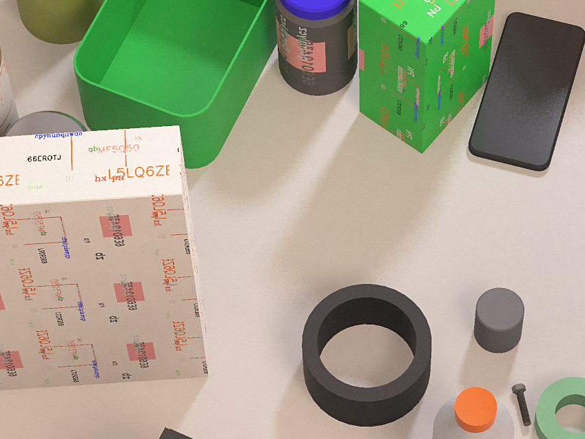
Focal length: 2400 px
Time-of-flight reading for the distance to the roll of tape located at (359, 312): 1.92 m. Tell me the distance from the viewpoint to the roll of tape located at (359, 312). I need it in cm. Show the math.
Distance ~ 192.0 cm (as stated)
No estimate is needed, so the answer is 192.0 cm.
